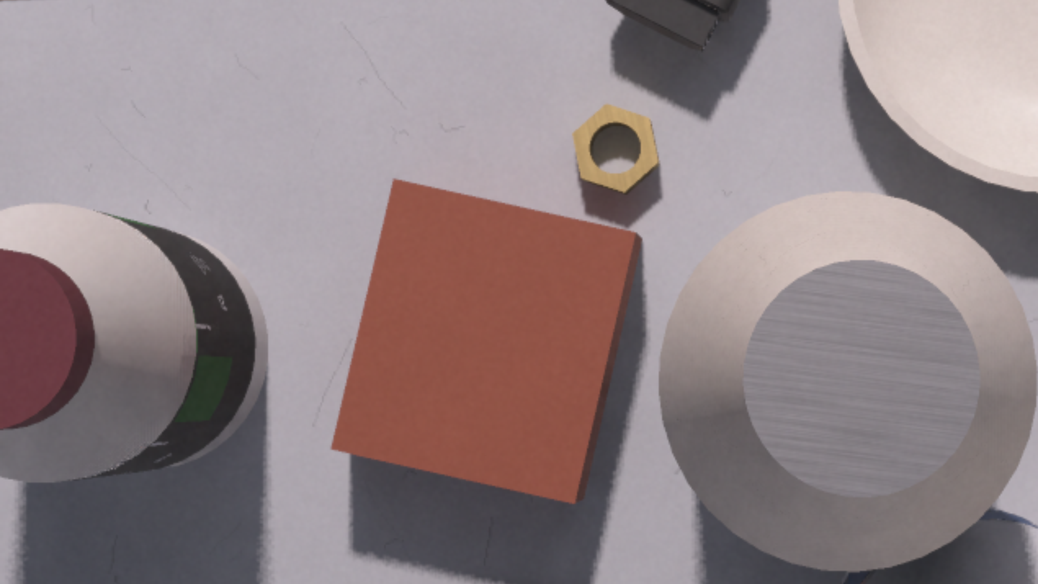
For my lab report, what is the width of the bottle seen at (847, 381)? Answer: 2.3 inches
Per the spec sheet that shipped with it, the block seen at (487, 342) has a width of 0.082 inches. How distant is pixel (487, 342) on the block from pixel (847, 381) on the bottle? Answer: 8.5 inches
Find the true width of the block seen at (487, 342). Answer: It looks closer to 2 inches, so I'd double-check that 0.082 inches.
